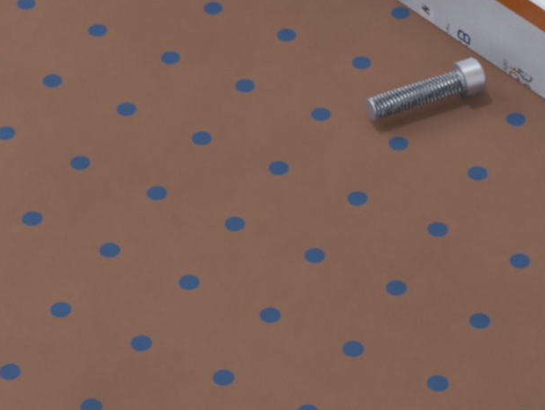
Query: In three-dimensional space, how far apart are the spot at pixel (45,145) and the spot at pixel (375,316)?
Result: A string stretched from the spot at pixel (45,145) to the spot at pixel (375,316) would measure 13 cm.
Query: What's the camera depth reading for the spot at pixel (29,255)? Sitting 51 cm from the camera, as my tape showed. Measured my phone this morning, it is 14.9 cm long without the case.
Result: Along the camera's viewing axis, the spot at pixel (29,255) is 51 cm out.
